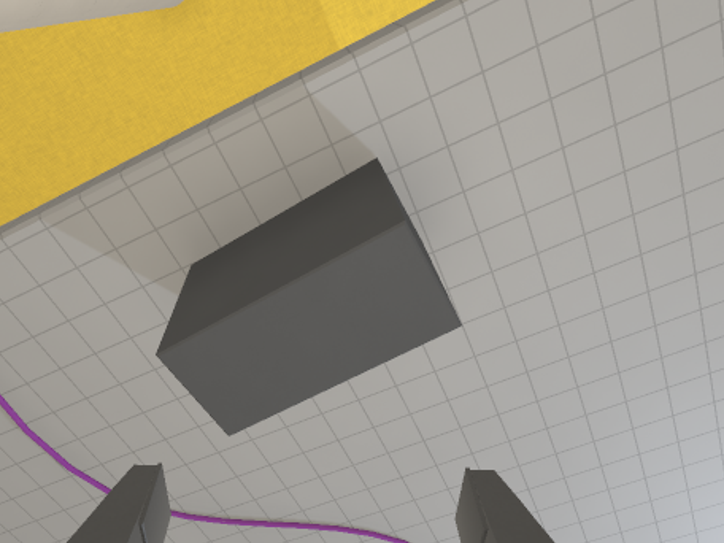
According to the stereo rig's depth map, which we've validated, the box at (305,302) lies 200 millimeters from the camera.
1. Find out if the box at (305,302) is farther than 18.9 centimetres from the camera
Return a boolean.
true
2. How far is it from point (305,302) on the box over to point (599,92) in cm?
16.5 centimetres
